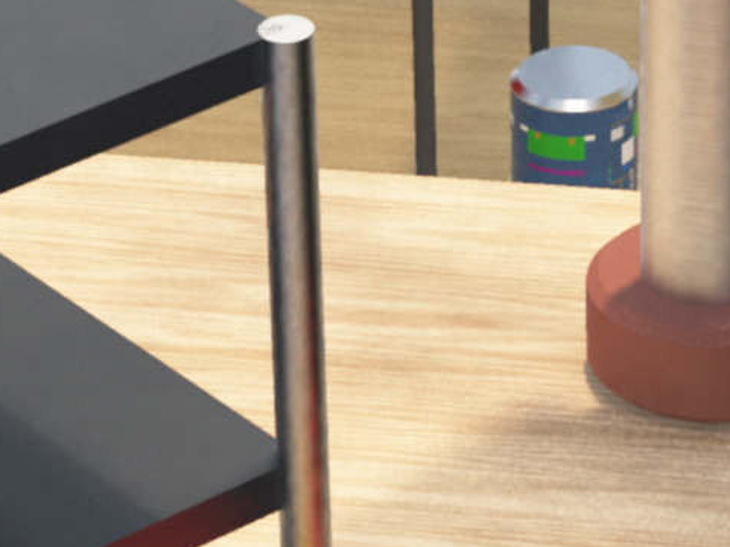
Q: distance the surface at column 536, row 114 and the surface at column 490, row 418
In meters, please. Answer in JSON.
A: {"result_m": 1.07}
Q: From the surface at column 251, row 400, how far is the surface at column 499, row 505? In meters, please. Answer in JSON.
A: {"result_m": 0.1}
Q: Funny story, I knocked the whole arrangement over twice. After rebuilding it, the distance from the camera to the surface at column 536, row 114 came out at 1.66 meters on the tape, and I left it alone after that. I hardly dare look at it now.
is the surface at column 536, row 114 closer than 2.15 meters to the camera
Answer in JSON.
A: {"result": true}
